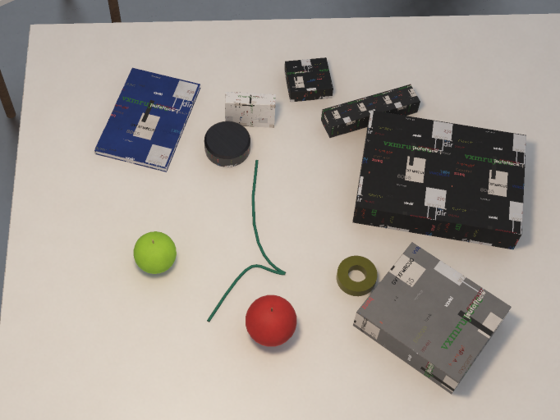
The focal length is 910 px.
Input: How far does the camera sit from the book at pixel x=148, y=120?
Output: 171 centimetres.
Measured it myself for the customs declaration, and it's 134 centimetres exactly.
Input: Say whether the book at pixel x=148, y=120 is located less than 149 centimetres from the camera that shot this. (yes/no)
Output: Yes.
